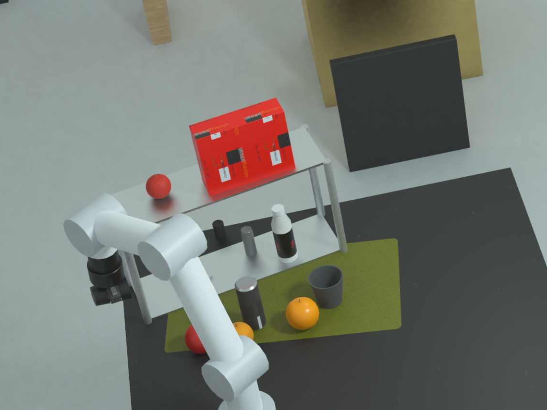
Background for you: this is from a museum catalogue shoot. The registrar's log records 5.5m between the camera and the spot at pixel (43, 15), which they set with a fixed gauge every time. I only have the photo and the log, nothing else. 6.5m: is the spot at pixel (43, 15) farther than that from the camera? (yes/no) no
